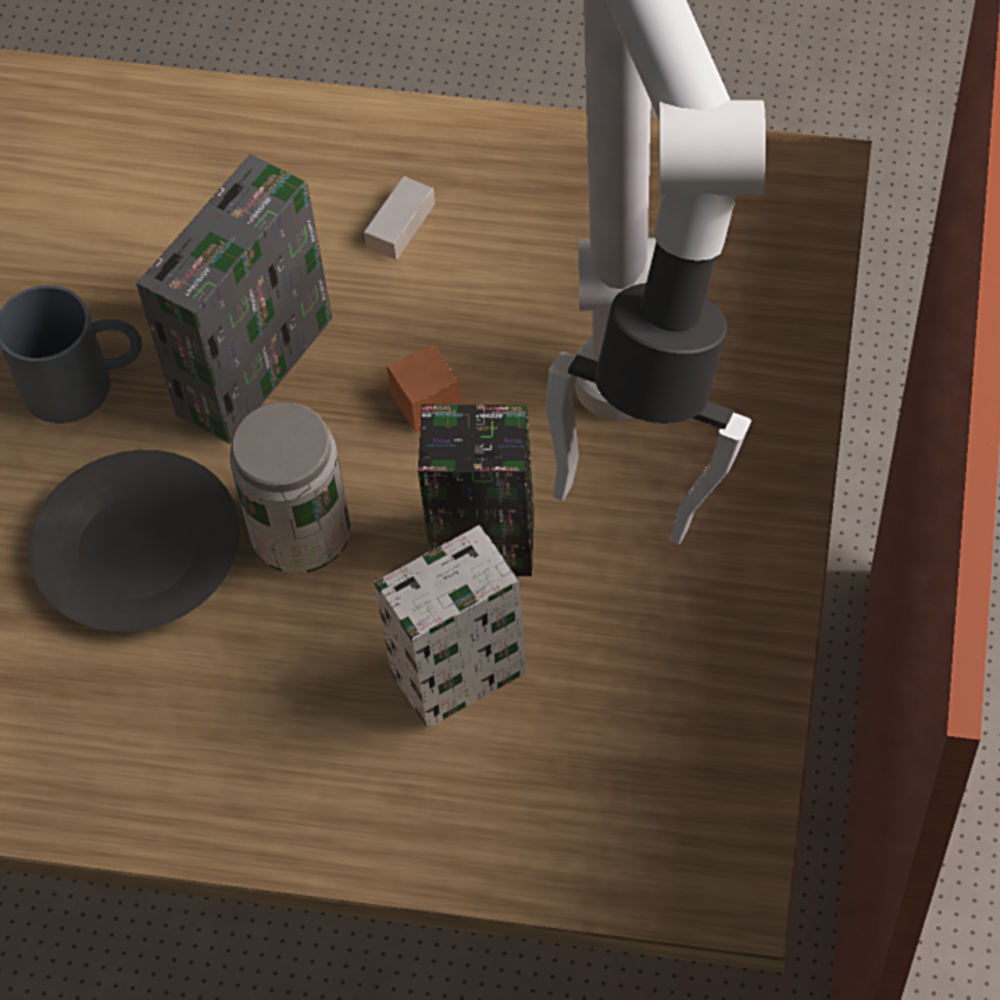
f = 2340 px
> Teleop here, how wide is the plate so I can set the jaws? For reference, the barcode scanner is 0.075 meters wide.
0.18 meters.
